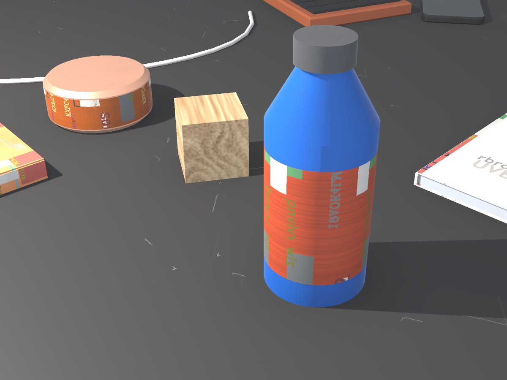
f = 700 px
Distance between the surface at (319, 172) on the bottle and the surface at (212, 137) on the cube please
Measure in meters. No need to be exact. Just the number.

0.15

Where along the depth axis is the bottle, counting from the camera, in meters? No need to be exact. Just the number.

0.33

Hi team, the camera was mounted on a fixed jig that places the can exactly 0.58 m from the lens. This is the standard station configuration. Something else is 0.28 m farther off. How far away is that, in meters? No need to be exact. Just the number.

0.86

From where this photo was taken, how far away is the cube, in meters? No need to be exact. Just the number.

0.51

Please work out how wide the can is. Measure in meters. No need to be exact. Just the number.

0.09

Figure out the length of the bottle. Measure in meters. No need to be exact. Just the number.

0.16

